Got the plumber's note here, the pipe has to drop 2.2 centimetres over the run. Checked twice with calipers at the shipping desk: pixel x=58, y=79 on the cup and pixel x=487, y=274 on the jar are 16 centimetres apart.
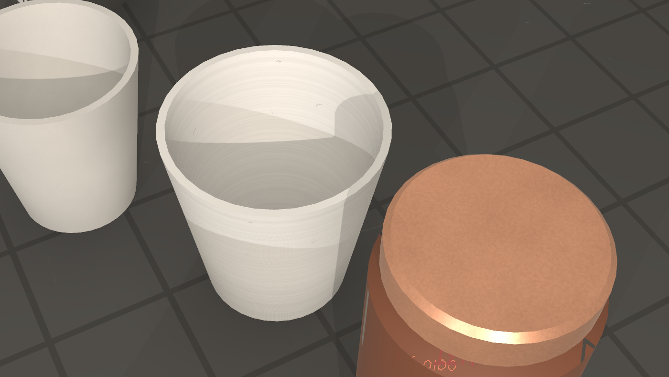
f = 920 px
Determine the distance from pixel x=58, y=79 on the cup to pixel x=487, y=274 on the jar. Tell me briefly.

No need to estimate: it's 16 centimetres.

